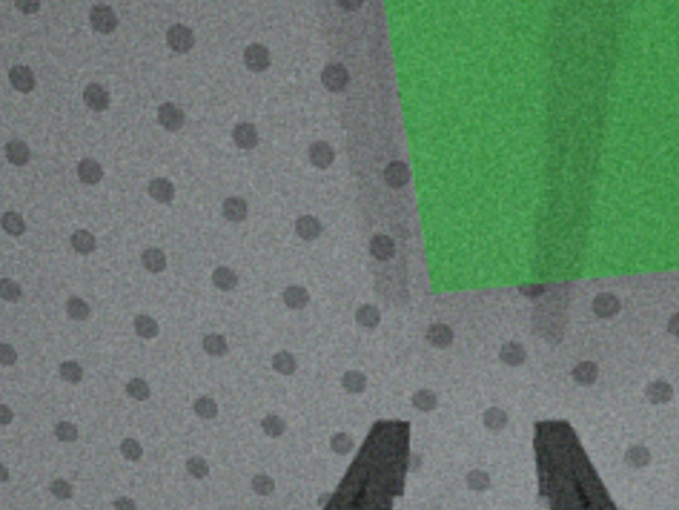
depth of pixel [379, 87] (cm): 14
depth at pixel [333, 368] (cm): 16
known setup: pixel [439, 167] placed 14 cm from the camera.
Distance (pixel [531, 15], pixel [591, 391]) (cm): 7
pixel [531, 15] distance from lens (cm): 13
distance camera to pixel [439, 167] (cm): 14
